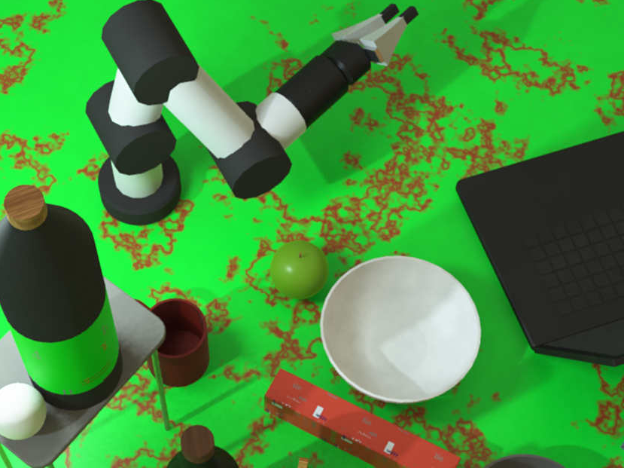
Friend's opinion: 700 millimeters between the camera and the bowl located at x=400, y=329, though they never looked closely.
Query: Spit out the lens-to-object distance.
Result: The distance from the camera to the bowl located at x=400, y=329 is 1523 millimeters.
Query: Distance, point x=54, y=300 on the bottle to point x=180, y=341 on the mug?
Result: The segment joining point x=54, y=300 on the bottle and point x=180, y=341 on the mug has a length of 520 millimeters.
